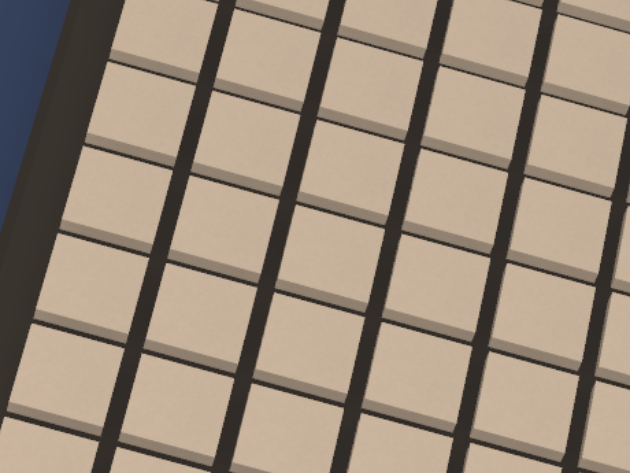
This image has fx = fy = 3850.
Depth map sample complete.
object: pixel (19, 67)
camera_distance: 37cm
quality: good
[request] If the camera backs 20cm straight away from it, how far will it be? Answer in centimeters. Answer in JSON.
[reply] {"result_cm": 57}
